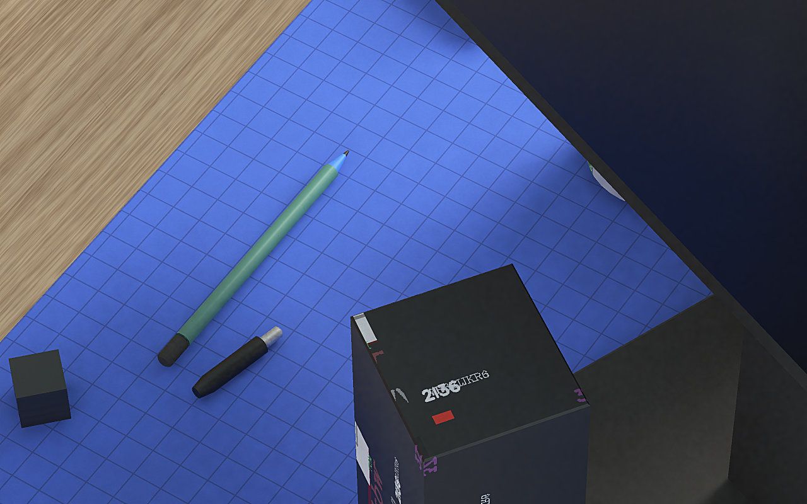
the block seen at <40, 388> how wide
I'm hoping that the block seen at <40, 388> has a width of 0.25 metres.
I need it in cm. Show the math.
Depth ≈ 143.1 cm
Endpoints: (14, 393), (65, 383)
Apparent size = √((65 − 14)² + (393 − 383)²) = 52 px
Focal length ≈ 3360 px
Real size = depth × apparent size ÷ focal length = 143.1 × 52 ÷ 3360 = 2.2 cm
